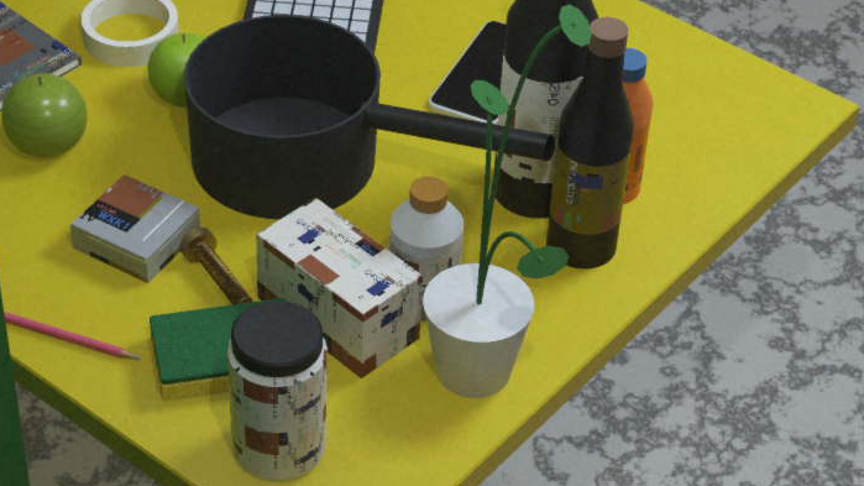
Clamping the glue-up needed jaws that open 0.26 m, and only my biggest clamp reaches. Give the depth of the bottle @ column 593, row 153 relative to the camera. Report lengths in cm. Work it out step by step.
Real size ≈ 5.9 cm
Endpoints: (557, 138), (631, 147)
Size in the image = sqrt((631 - 557)^2 + (147 - 138)^2) = 75 px
Focal length ≈ 2000 px
Depth = focal length * real size / size in the image = 2000 * 5.9 / 75 = 157.3 cm
